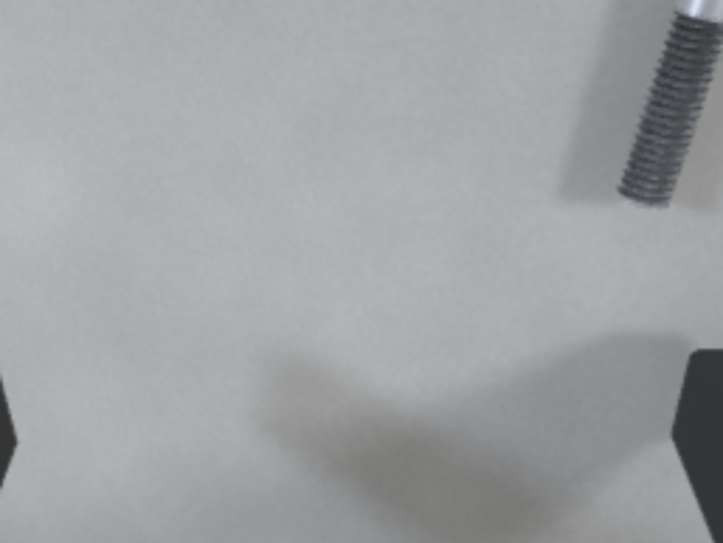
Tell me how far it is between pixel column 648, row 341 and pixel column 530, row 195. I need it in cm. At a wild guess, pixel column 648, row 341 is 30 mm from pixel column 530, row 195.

Approximately 2.2 centimetres.

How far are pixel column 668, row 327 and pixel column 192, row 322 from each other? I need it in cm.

About 6 centimetres apart.

